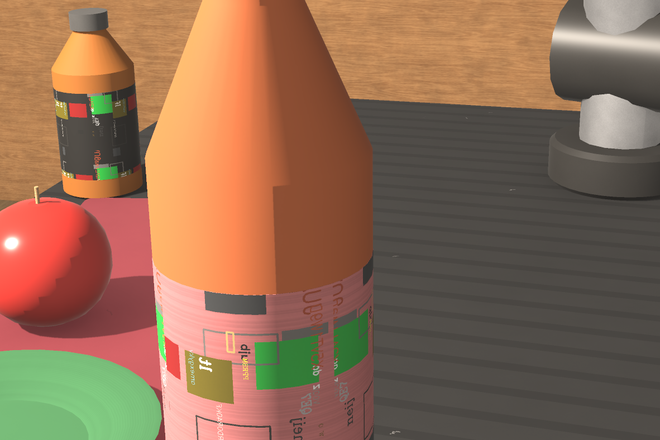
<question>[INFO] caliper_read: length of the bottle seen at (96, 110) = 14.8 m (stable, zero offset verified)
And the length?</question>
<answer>That 14.8 m doesn't fit this picture. I'd estimate 14.8 cm.</answer>
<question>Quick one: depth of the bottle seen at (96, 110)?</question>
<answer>I'd say 89.4 cm.</answer>
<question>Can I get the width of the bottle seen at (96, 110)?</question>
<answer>6.4 cm, roughly.</answer>
